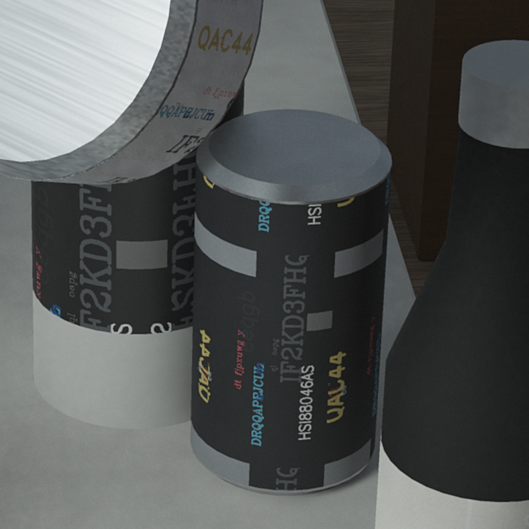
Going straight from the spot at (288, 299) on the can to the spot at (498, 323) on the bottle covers 185 millimetres.
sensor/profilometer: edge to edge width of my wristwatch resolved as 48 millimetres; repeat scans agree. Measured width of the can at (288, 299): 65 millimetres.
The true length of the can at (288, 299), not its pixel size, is 135 millimetres.
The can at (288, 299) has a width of 65 millimetres.
